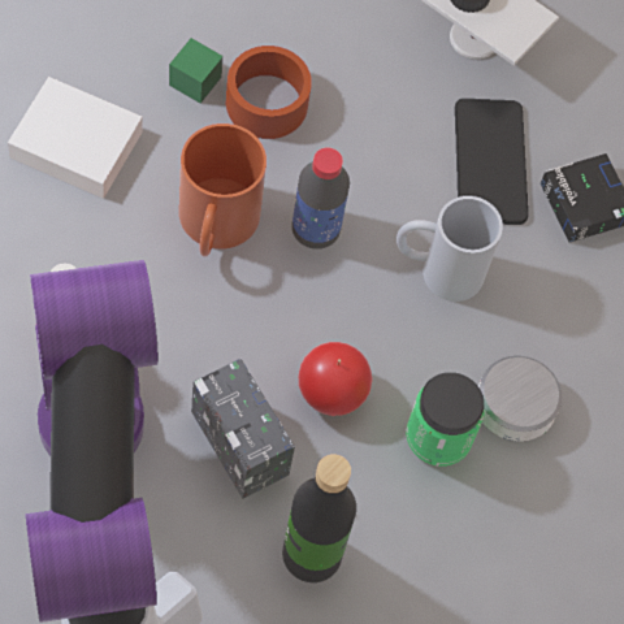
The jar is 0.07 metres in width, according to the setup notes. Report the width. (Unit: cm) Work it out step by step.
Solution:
True size ~ 7.0 cm (as stated)
So the width is 7.0 cm.
